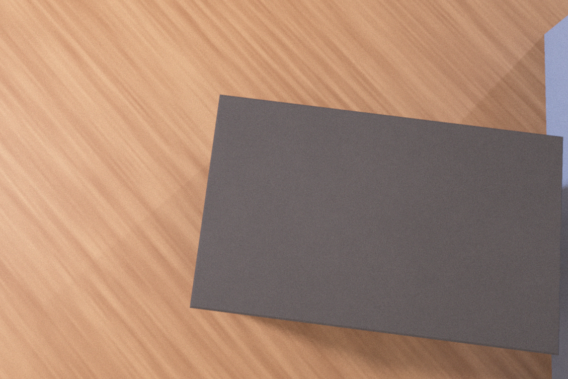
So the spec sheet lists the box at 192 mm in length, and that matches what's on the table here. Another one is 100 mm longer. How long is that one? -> 292 mm
